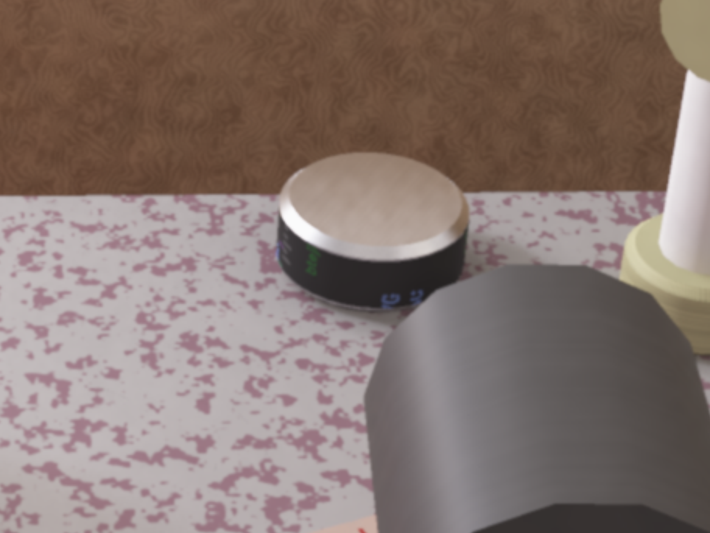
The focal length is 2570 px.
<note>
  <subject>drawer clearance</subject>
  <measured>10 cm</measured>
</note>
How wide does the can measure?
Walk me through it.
Distance from the camera ≈ 113.3 cm
Opposite edges: (277, 226), (465, 238)
Apparent size = √((465 − 277)² + (238 − 226)²) = 188 px
Real size = distance from the camera × apparent size ÷ focal length = 113.3 × 188 ÷ 2570 = 8.3 cm
